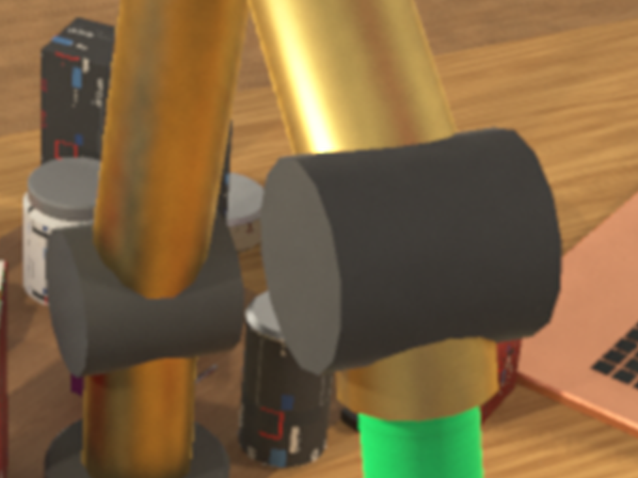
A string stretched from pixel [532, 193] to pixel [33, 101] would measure 2346 mm.
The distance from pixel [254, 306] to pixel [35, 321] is 251 mm.
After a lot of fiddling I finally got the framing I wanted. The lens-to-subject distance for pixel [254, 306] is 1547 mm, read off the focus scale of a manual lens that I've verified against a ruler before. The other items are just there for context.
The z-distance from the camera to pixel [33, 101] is 3154 mm.
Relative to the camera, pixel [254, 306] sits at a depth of 1547 mm.
